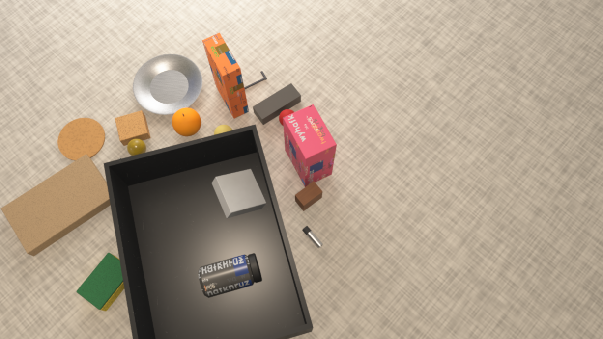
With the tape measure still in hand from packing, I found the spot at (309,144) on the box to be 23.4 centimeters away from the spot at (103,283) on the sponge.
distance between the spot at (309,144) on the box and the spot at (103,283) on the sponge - 23.4 centimeters.
